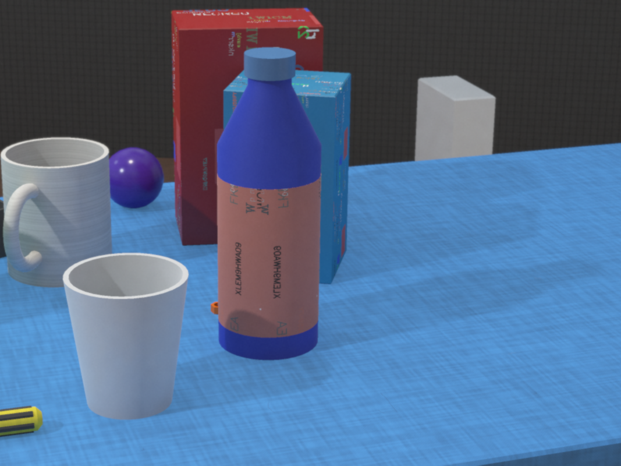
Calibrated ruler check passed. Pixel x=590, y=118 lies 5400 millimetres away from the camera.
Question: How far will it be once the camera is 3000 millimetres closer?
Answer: 2400 millimetres.

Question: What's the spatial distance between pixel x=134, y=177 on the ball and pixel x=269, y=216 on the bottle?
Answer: 361 millimetres.

